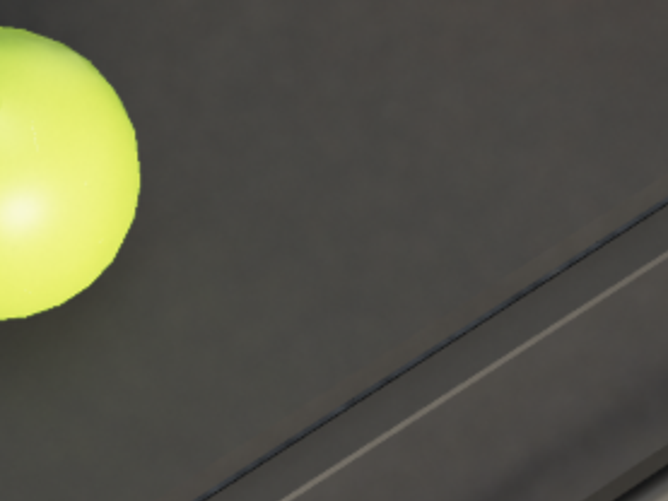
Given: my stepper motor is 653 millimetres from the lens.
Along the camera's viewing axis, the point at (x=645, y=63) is 967 millimetres out.
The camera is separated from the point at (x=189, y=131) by 958 millimetres.
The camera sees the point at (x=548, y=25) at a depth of 972 millimetres.
